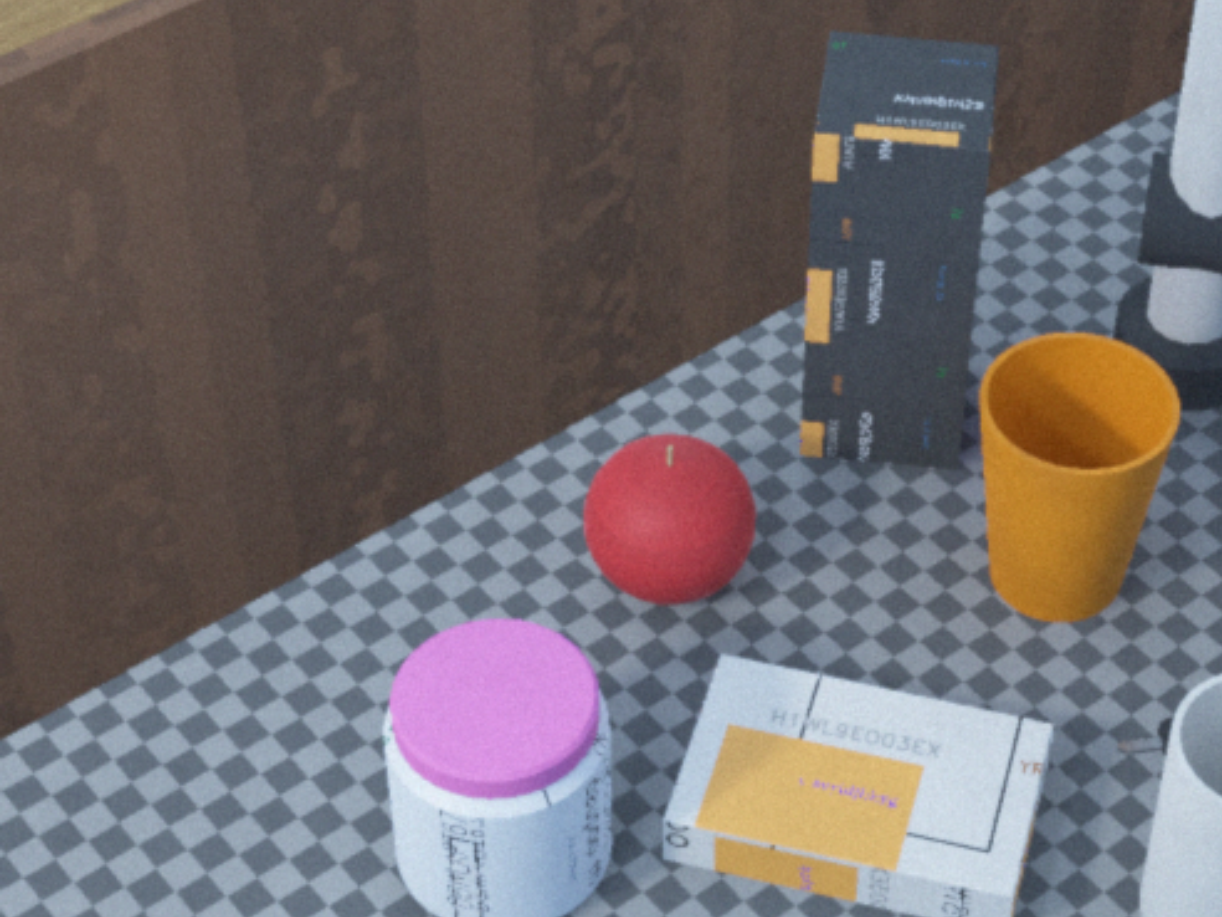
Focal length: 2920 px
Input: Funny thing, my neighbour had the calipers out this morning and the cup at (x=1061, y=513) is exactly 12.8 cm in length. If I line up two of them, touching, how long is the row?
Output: 25.6 cm
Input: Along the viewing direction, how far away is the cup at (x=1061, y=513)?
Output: roughly 123.9 cm
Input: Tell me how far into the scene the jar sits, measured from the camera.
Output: roughly 110.6 cm
